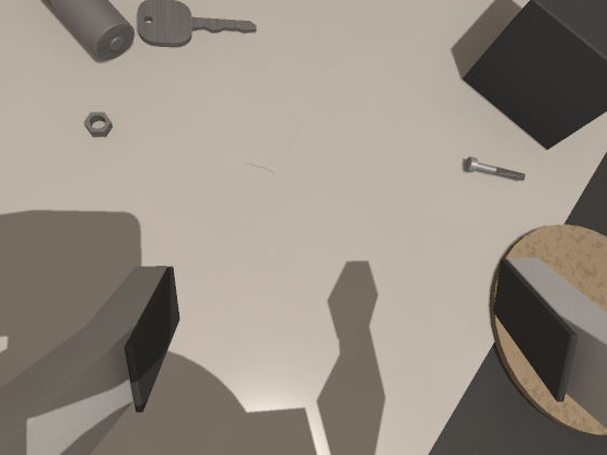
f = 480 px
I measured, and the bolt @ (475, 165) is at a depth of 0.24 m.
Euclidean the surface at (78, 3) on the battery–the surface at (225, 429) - 0.186 m.
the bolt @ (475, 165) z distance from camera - 0.24 m.
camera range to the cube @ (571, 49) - 0.214 m.
